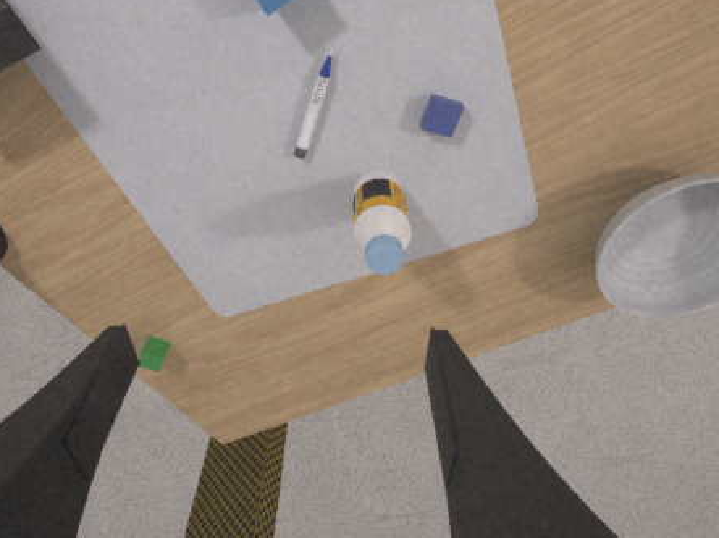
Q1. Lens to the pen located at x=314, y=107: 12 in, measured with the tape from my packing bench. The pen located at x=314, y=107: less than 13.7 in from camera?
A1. Yep.

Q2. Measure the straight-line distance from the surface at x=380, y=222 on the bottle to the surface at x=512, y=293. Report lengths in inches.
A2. It comes to 7 in.

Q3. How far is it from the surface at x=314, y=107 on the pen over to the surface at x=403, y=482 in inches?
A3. 72.8 in

